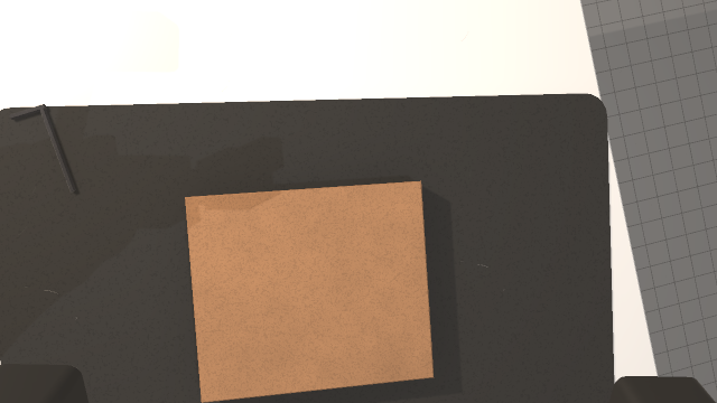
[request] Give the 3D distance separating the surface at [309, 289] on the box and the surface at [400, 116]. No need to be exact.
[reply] About 0.14m
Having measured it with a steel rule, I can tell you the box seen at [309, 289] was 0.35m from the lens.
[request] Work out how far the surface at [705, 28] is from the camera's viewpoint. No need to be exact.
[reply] About 1.37m
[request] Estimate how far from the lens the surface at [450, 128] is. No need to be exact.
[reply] About 0.38m
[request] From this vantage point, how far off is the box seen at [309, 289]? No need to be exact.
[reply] 0.35m
